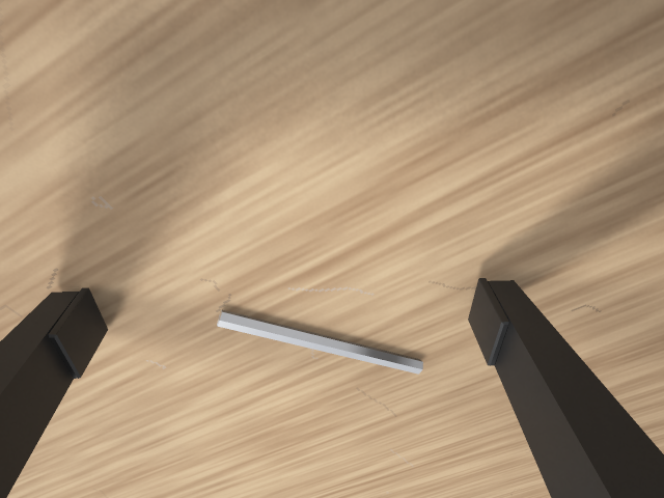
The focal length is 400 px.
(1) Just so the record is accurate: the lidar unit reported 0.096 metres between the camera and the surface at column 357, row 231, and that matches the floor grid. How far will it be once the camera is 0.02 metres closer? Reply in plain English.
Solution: Going by the figure you gave, it's 0.076 metres.
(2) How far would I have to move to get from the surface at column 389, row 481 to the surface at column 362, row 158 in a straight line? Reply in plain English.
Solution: I get 0.144 metres.
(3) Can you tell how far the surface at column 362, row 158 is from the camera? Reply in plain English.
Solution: It's 0.085 metres away.
